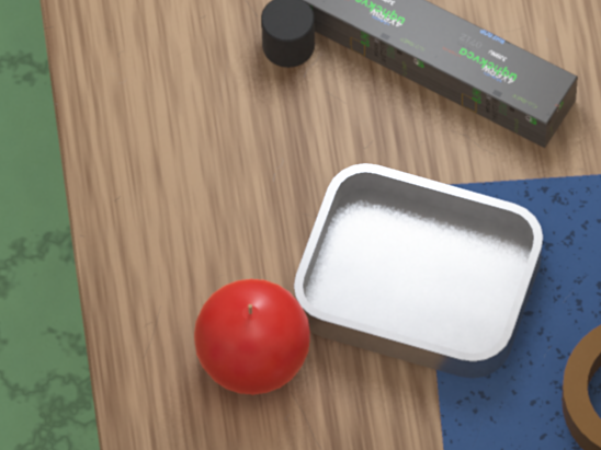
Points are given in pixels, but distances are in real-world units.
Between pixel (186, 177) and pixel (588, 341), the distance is 1 ft.
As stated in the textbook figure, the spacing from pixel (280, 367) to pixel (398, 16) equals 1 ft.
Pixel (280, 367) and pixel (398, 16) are 1 ft apart.
